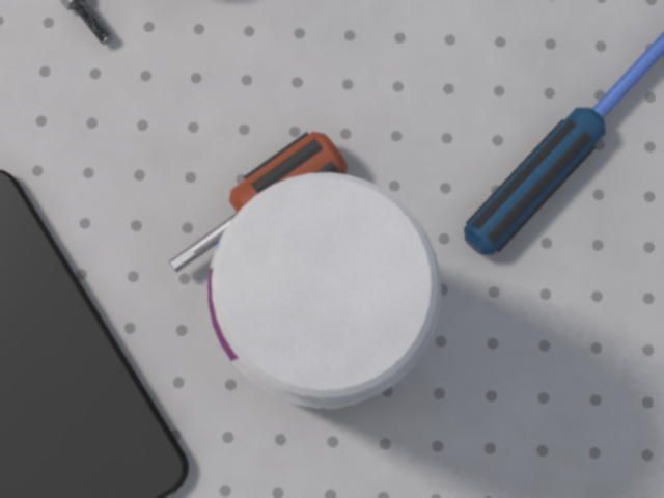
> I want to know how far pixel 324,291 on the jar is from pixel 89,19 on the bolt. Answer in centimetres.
20
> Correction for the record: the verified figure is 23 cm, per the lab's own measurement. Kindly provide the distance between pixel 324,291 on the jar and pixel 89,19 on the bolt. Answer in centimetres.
23
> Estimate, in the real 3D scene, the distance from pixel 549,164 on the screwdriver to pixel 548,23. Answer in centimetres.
7
